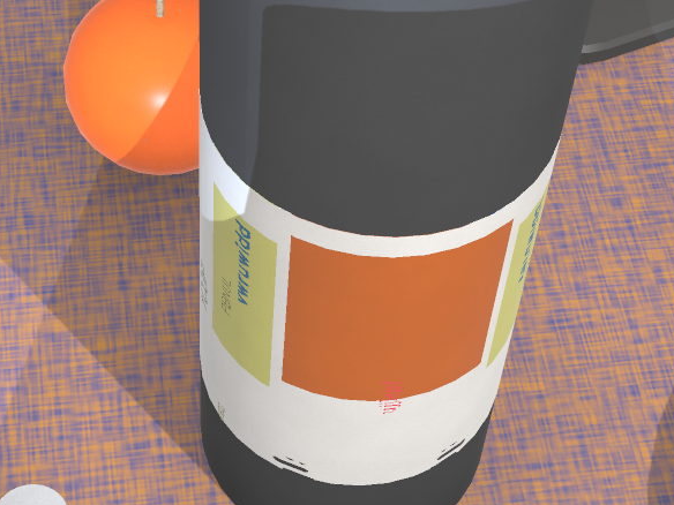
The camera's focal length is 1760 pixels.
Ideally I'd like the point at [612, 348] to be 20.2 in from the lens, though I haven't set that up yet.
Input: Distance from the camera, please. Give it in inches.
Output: 22.5 in
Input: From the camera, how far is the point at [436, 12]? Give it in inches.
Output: 13.4 in
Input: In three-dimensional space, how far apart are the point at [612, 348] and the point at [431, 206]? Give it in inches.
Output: 7.8 in
